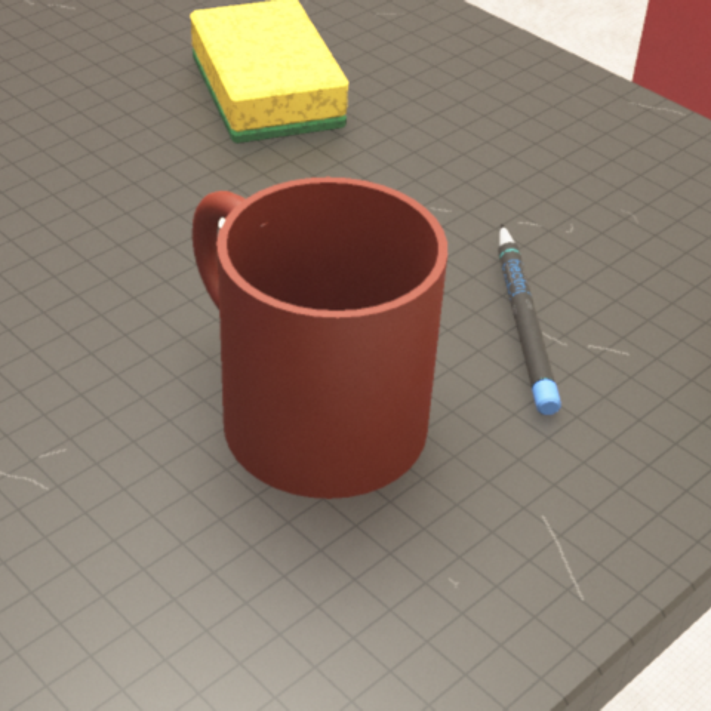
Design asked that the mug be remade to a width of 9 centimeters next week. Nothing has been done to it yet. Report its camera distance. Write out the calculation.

Physical size: about 7.4 cm
Edges: (221, 353), (438, 321)
Size in the image = sqrt((438 - 221)^2 + (353 - 321)^2) = 219 px
Focal length: about 1320 px
Distance = focal length * physical size / size in the image = 1320 * 7.4 / 219 = 44.6 cm
